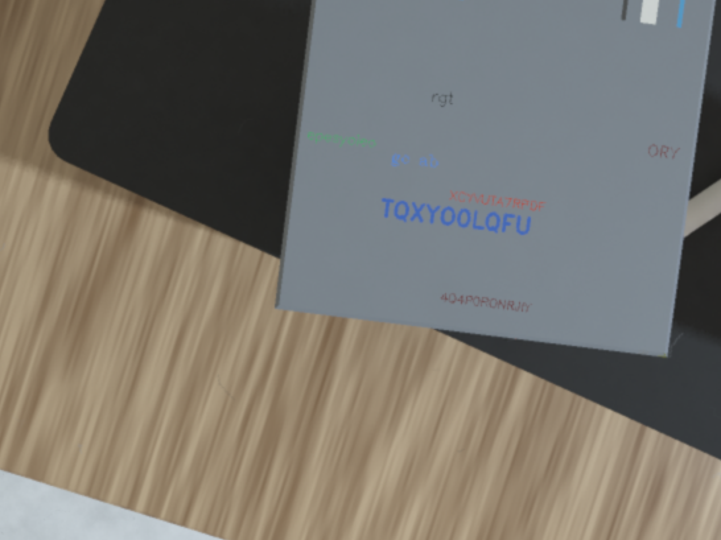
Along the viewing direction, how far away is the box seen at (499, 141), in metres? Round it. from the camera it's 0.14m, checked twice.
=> 0.14
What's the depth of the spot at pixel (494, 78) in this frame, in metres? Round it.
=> 0.14
